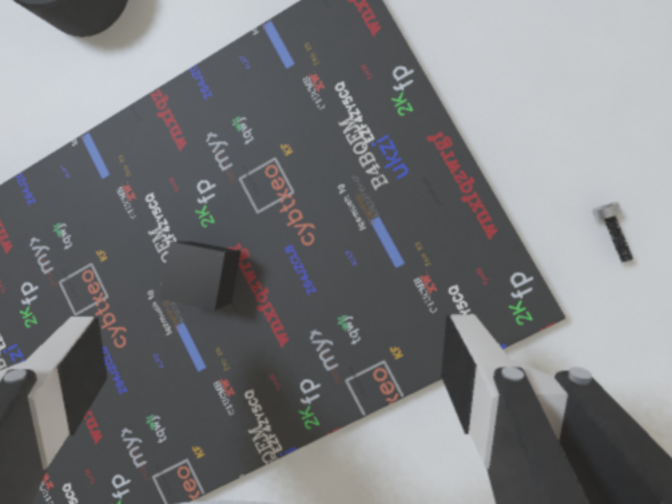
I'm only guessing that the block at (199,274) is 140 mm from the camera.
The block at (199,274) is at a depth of 192 mm.
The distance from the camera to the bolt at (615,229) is 203 mm.
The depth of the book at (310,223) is 210 mm.
